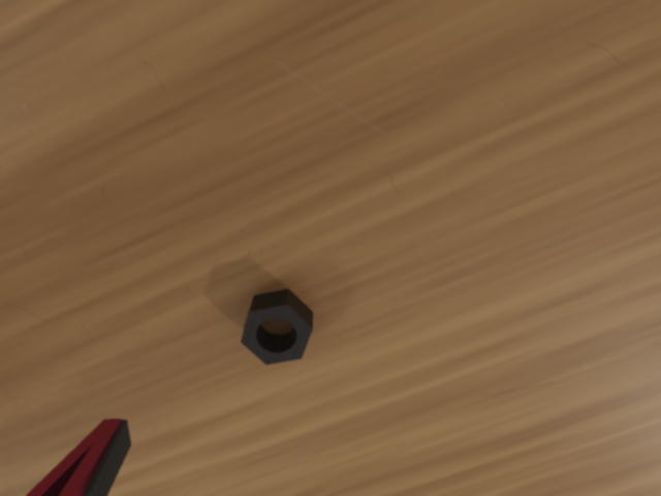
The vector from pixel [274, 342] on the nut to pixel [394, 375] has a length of 4.2cm.
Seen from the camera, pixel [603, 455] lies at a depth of 22.2cm.
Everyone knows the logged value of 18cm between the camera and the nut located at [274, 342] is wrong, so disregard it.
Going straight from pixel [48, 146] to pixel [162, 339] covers 6.7cm.
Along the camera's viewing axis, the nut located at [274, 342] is 19.5cm out.
